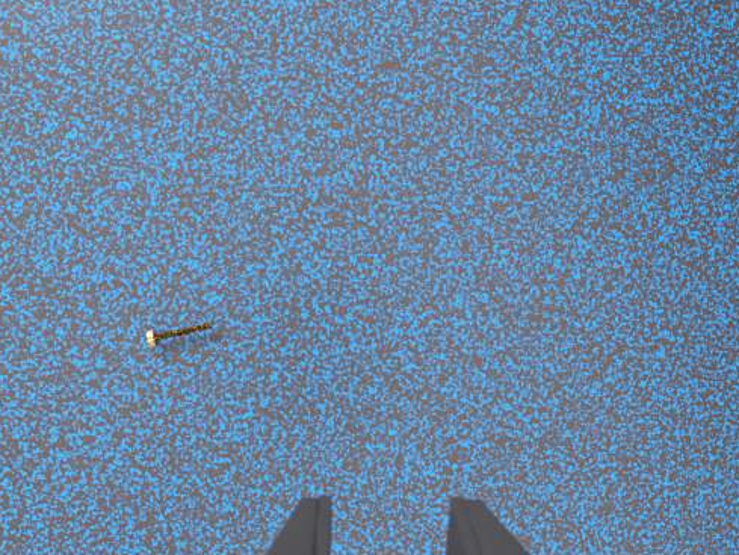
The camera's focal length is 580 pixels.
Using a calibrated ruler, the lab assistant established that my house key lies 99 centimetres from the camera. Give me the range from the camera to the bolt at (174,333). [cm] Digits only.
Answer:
24.4
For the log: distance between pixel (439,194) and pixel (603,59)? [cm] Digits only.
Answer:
9.8
